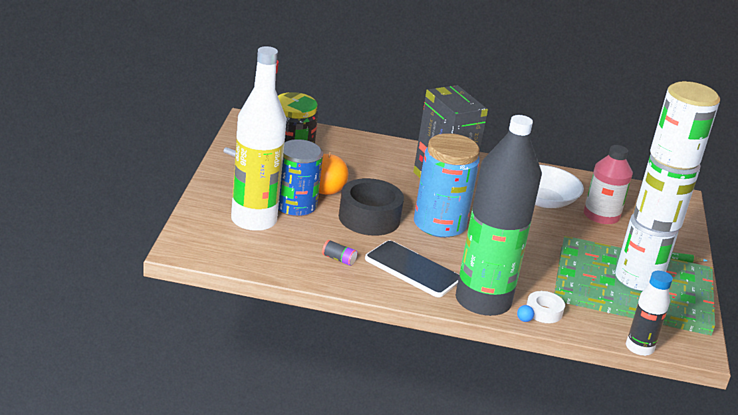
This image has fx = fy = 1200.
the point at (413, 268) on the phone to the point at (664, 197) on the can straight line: 0.39 m.
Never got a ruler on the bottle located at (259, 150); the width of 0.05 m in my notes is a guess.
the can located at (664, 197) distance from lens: 1.78 m.
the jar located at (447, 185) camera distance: 1.93 m.
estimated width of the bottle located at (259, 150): 0.07 m.
